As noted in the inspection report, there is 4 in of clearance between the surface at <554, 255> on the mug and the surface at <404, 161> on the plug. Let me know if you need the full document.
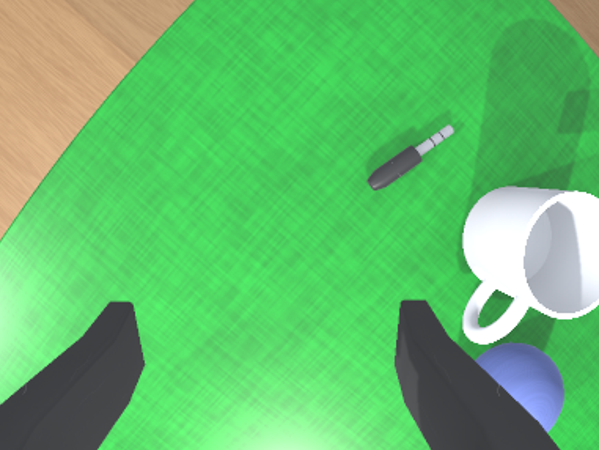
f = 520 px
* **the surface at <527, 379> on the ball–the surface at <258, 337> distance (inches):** 5
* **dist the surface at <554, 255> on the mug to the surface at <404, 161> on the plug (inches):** 4
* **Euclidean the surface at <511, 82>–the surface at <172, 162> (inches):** 7
